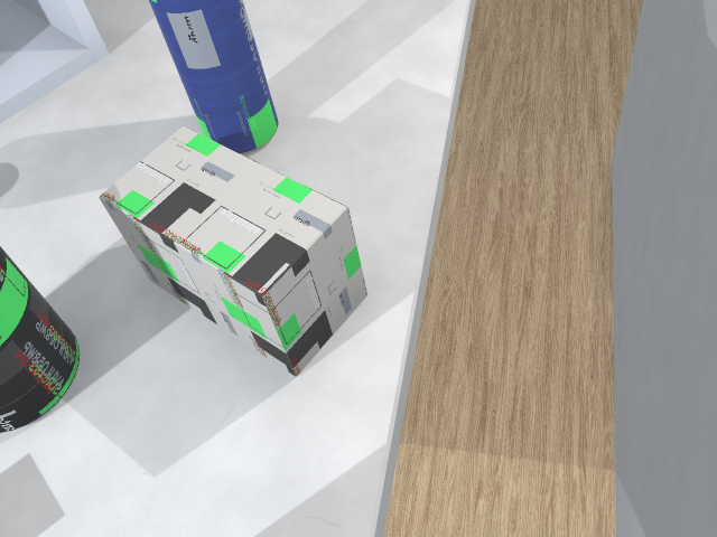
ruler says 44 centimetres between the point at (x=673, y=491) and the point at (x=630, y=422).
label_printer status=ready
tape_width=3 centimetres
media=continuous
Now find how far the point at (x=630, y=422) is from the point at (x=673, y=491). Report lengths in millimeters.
440
